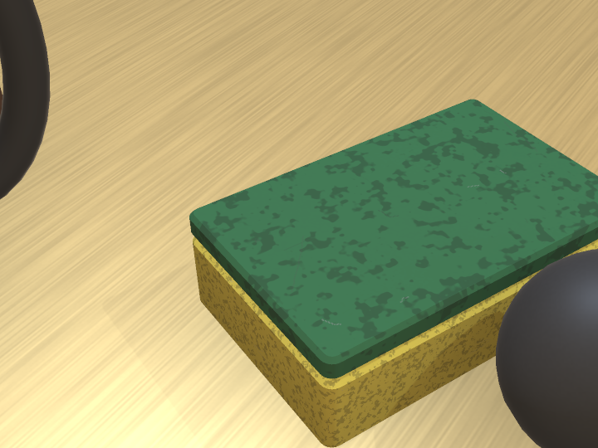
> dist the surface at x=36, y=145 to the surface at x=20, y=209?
4.7 centimetres
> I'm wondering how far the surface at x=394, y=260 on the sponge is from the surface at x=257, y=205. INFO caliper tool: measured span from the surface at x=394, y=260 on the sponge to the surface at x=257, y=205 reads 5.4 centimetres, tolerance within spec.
5.4 centimetres
